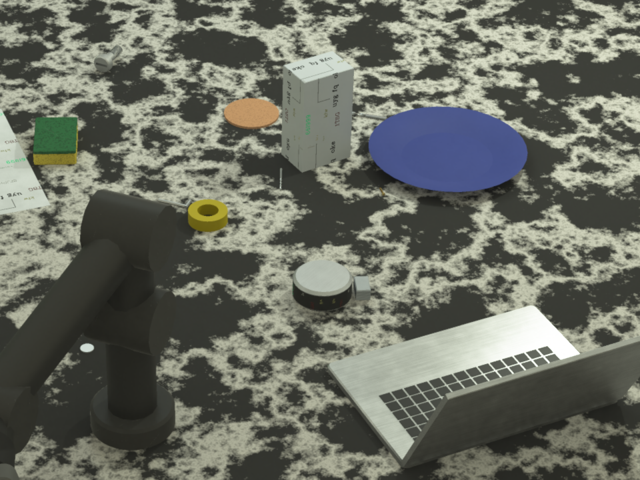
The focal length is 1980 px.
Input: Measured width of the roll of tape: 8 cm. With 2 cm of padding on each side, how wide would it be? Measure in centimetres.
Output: 12 cm
